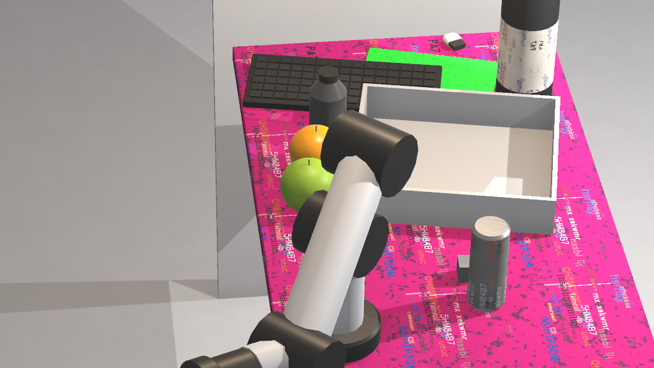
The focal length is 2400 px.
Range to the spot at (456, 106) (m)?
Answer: Estimated at 3.66 m.
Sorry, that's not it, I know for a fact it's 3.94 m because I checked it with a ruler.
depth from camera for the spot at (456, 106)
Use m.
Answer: 3.94 m.
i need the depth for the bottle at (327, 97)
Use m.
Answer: The camera is 3.86 m from the bottle at (327, 97).
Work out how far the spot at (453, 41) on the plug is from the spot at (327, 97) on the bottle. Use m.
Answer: Straight line: 0.37 m.
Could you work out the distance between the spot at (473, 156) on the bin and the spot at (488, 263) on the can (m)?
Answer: Straight line: 0.39 m.
